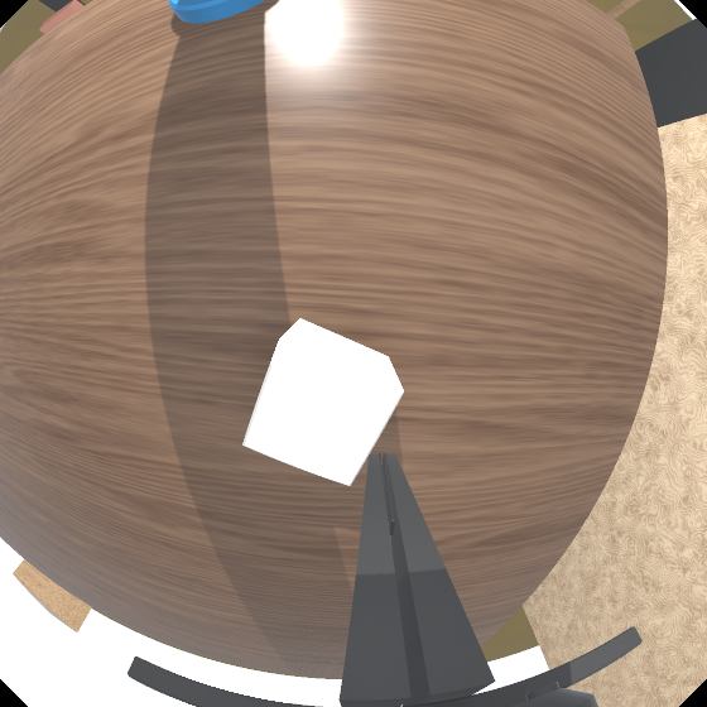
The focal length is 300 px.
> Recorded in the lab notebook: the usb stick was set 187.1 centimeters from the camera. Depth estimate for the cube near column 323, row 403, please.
about 11.5 centimeters
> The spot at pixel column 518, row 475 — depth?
about 19.2 centimeters
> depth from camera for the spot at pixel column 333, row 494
about 19.1 centimeters
